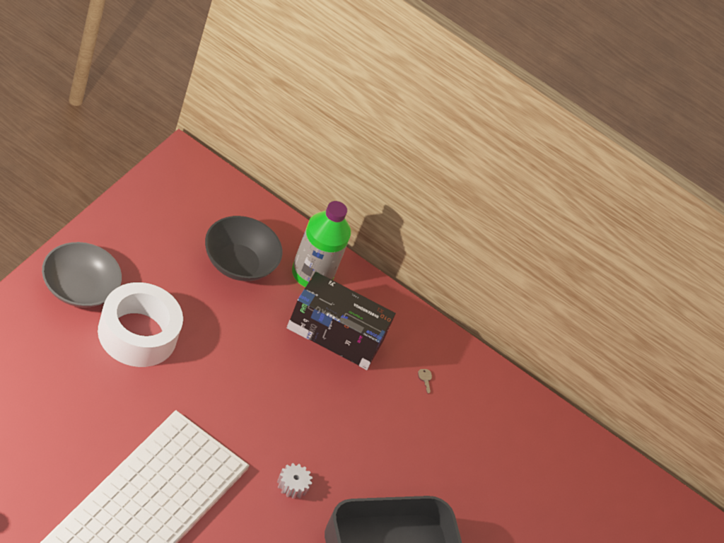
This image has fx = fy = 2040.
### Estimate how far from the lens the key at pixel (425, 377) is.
3.01 metres

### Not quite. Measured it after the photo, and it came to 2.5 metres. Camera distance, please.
2.5 metres

